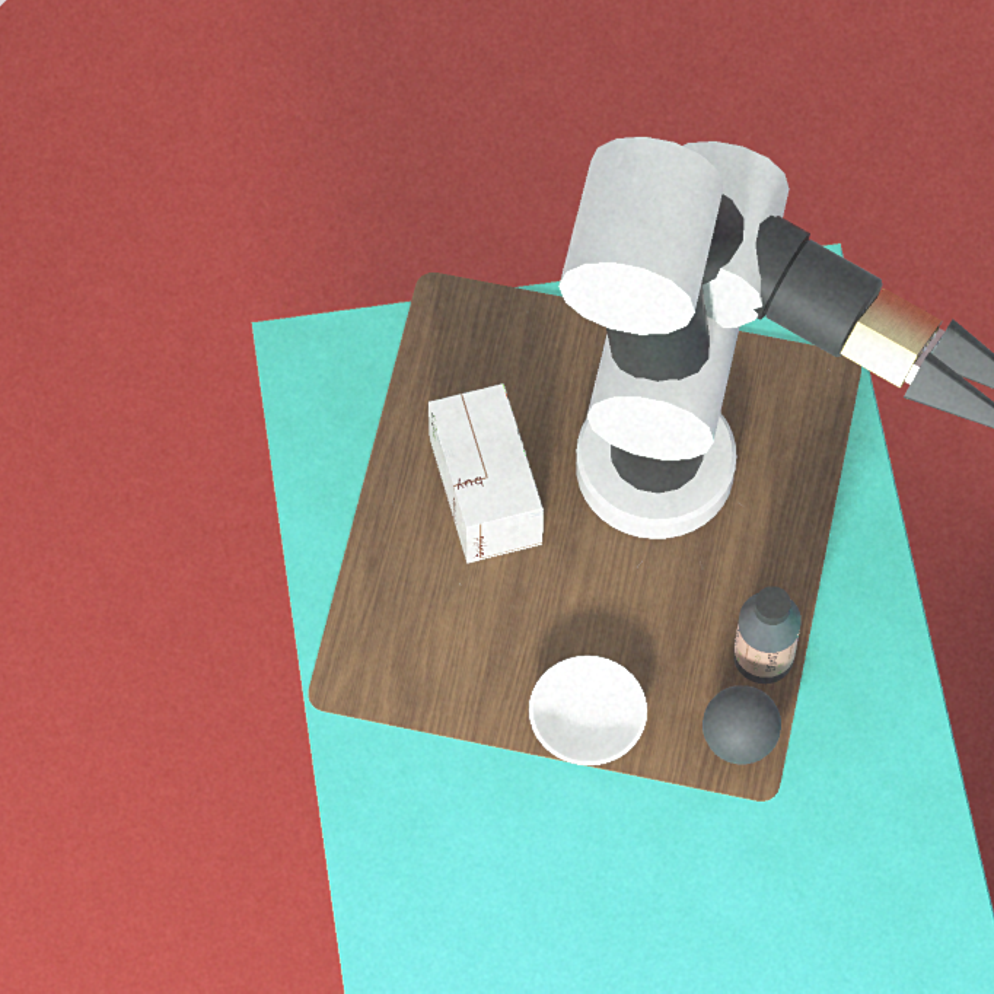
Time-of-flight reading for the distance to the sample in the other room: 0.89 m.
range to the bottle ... 2.91 m
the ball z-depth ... 2.9 m
